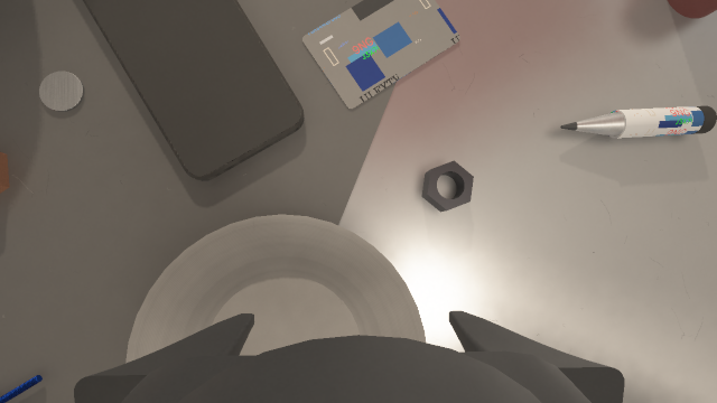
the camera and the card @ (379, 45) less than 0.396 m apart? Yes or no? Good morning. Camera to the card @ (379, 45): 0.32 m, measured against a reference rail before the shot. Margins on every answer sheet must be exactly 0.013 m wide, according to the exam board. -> Yes.
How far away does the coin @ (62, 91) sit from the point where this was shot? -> Approximately 0.294 m.
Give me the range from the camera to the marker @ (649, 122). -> Approximately 0.311 m.
